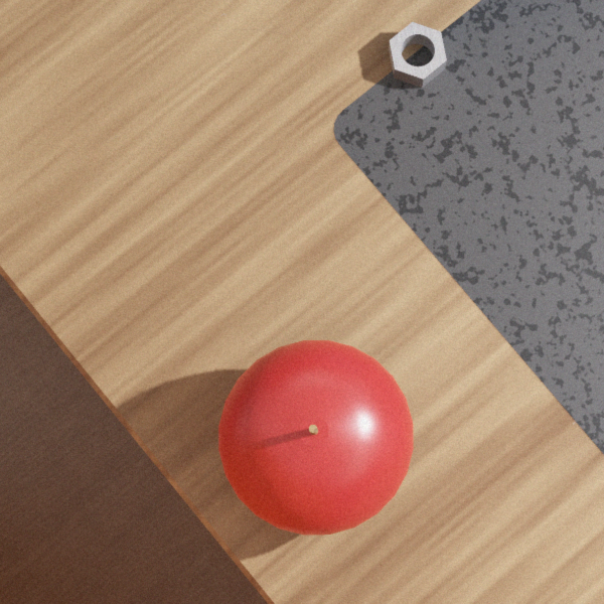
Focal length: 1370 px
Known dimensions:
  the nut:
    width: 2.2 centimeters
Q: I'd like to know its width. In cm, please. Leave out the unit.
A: 2.2
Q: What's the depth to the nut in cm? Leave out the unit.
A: 50.2
